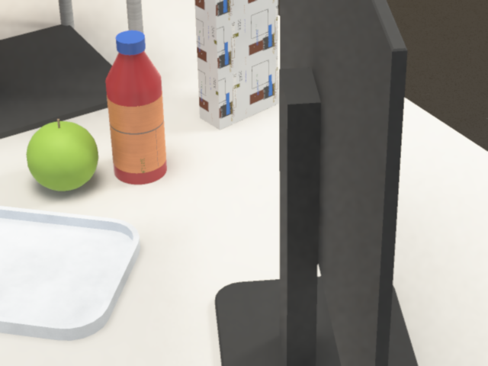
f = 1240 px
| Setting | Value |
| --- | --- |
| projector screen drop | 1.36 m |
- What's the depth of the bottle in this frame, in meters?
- It's 1.29 m away.
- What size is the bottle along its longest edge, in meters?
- close to 0.17 m
